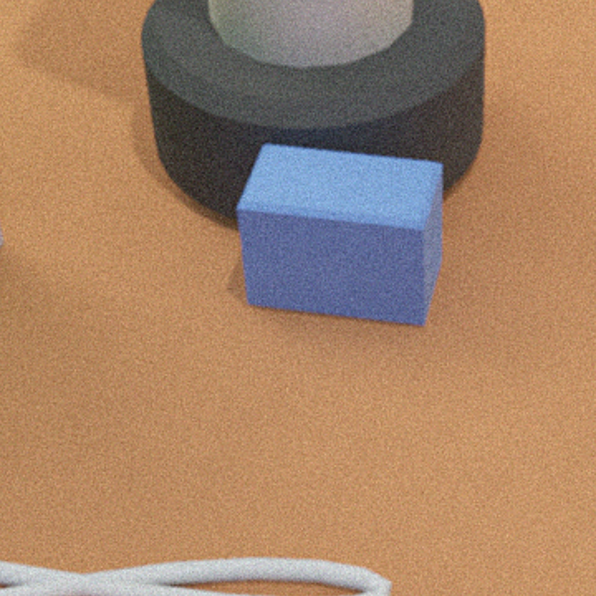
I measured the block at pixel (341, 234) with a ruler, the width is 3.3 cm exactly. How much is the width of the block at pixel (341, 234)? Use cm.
3.3 cm, going by the figure you gave.

